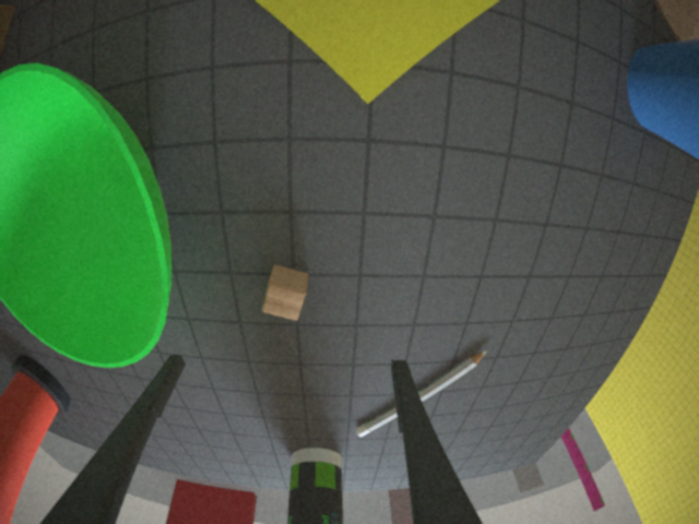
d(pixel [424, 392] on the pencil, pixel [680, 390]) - 42 centimeters.
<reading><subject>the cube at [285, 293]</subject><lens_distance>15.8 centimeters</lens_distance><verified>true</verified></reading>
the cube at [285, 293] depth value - 15.8 centimeters.
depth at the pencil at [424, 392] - 22.6 centimeters.
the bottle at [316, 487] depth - 23.9 centimeters.
